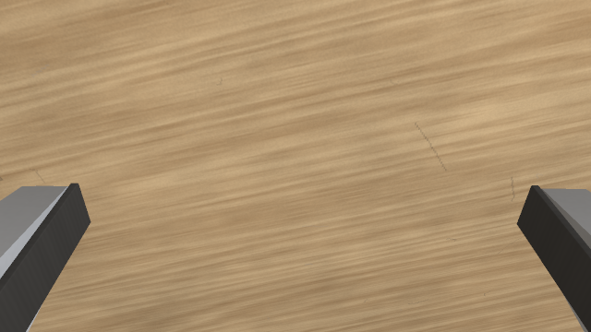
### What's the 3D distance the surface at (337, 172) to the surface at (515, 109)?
About 7.7 centimeters

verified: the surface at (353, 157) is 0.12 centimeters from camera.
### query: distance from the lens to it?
About 18.5 centimeters, going by the photo. Is 0.12 centimeters a typo?

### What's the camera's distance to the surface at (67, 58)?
About 14.6 centimeters

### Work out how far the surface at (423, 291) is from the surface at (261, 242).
About 10.9 centimeters

